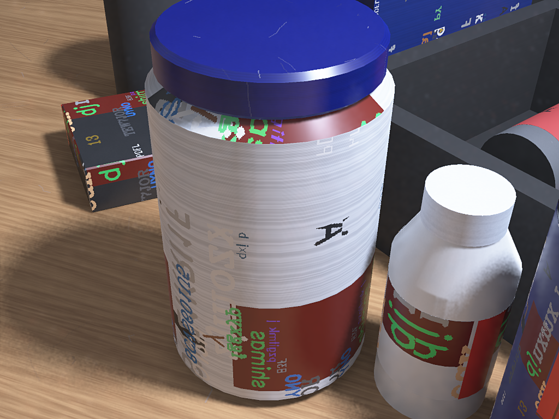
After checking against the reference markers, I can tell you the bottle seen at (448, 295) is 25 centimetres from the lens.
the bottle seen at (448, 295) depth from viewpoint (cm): 25
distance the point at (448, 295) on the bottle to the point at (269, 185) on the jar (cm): 7.9
